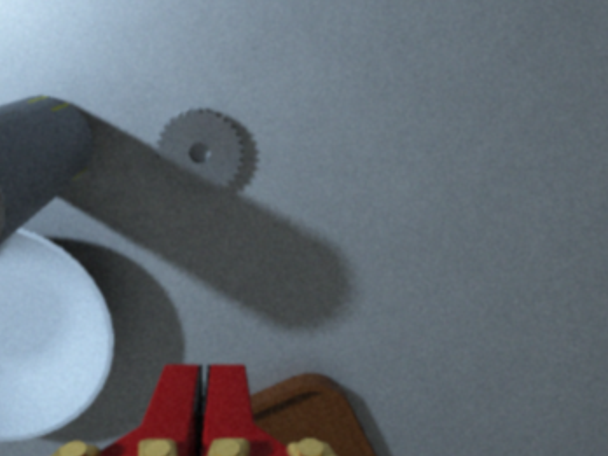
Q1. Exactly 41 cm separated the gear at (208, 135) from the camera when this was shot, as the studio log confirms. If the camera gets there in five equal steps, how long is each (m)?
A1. It works out to 0.082 meters.

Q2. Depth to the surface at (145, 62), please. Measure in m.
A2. It's 0.4 meters away.

